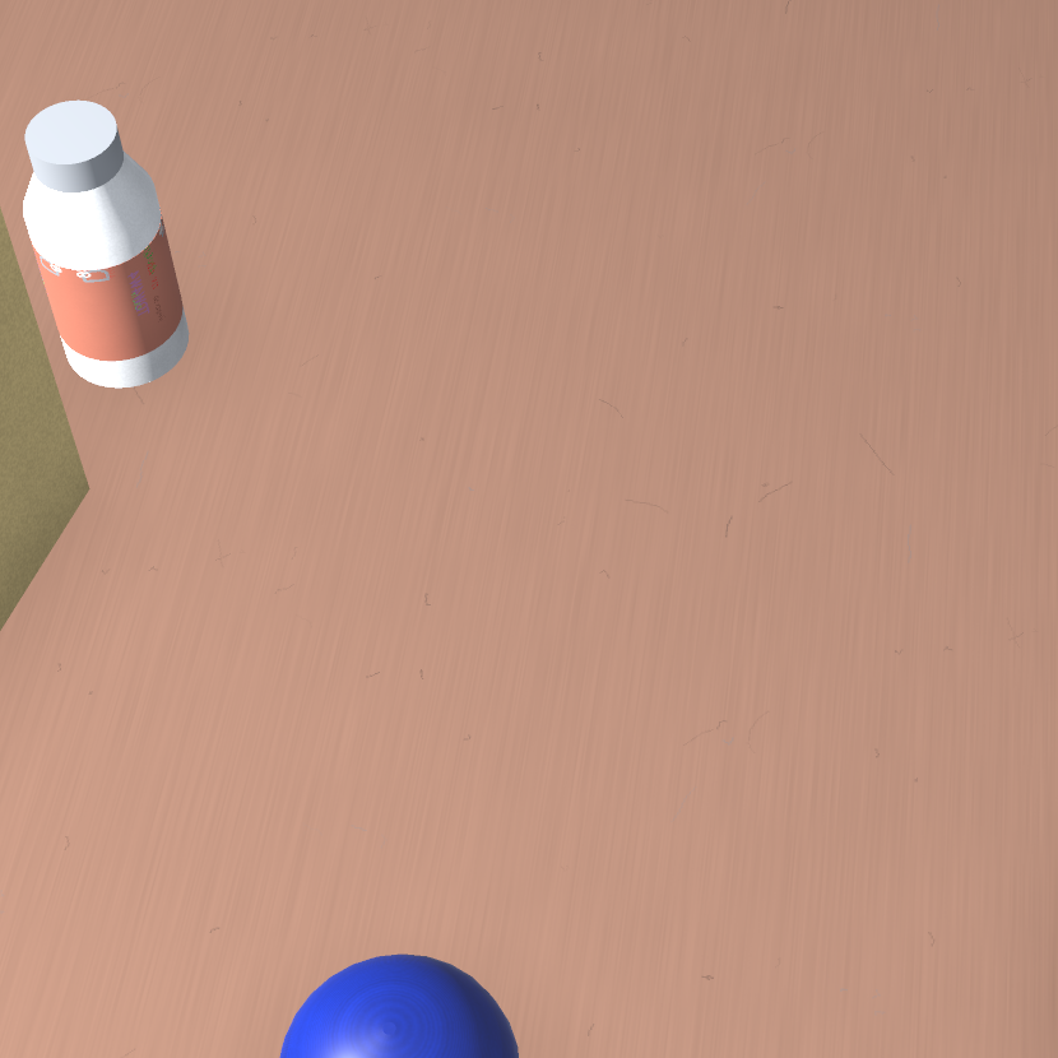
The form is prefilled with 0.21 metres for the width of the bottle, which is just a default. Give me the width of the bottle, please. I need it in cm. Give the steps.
Depth ~ 76.3 cm
Opposite edges: (37, 259), (163, 228)
Size in pixels = sqrt((163 - 37)**2 + (259 - 228)**2) = 130 px
Focal length ~ 2240 px
Real size = depth * size in pixels / focal length = 76.3 * 130 / 2240 = 4.4 cm
